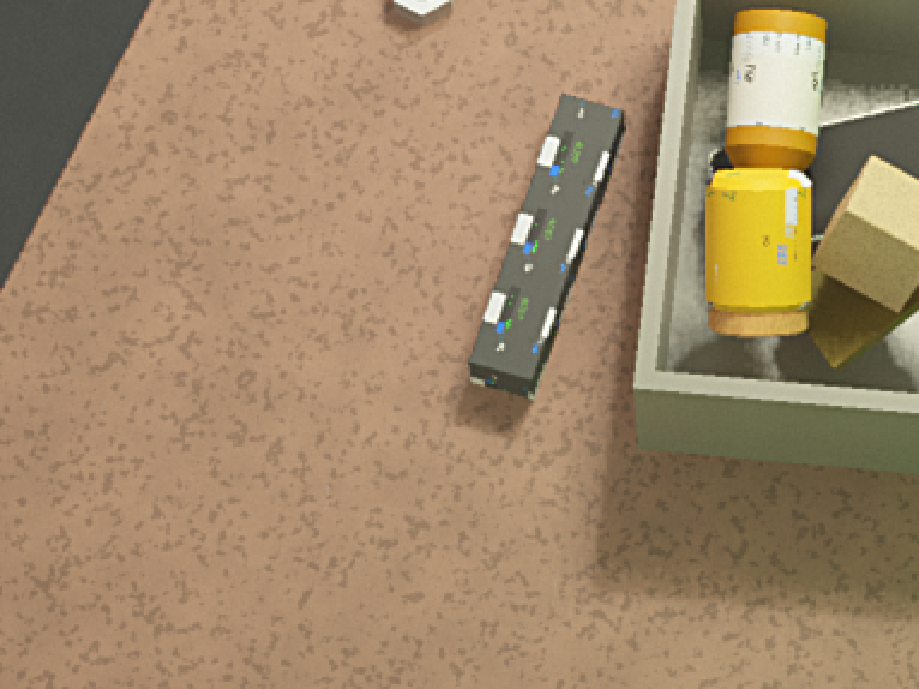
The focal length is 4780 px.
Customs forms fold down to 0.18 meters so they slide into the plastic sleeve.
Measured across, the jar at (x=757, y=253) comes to 0.06 meters.
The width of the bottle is 0.06 meters.
